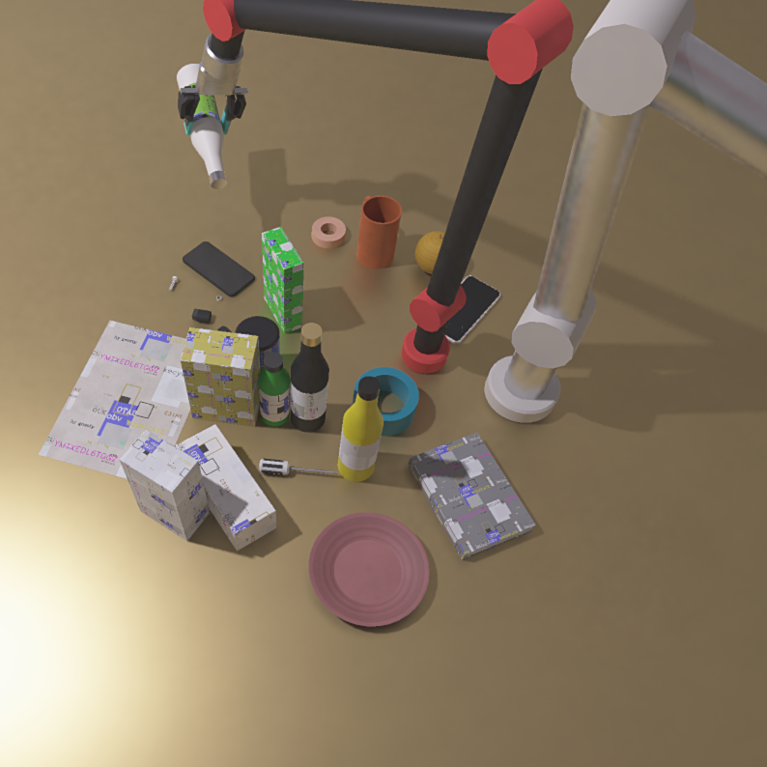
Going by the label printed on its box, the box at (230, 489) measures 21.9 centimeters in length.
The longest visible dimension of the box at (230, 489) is 21.9 centimeters.
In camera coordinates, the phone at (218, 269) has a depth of 162.4 centimeters.
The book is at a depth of 133.8 centimeters.
